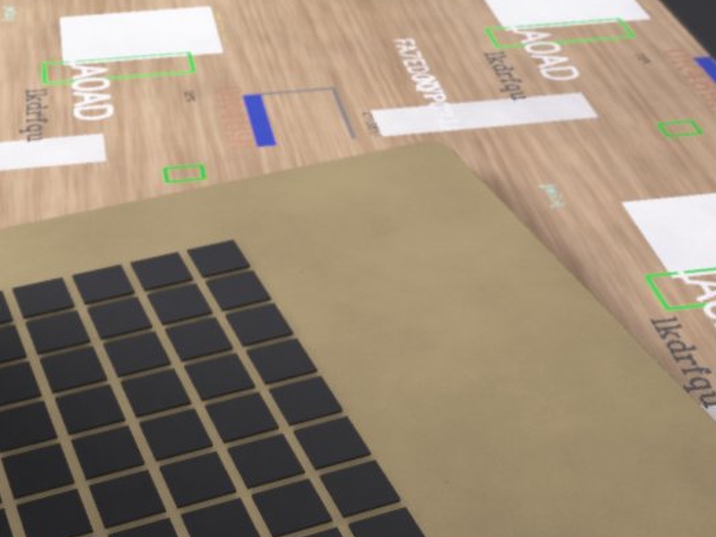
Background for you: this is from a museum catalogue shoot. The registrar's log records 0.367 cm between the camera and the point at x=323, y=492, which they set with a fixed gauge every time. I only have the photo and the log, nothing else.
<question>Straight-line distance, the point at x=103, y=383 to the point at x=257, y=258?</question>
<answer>~0.076 m</answer>
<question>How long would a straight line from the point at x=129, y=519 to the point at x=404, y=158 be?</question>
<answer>~0.198 m</answer>
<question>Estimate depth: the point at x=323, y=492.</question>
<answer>About 0.367 m, going by the photo. Is 0.367 cm a typo?</answer>
